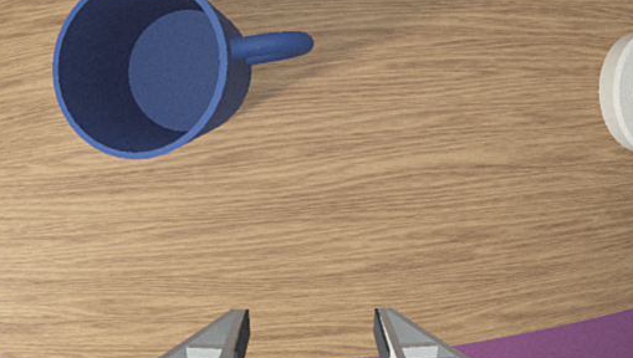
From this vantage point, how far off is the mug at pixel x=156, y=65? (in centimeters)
About 26.8 centimetres
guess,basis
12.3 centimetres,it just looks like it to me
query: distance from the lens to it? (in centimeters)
About 26.8 centimetres
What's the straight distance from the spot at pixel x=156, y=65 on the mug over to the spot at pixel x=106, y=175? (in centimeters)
About 7.9 centimetres
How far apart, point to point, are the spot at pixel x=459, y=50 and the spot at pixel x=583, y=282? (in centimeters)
About 19.9 centimetres
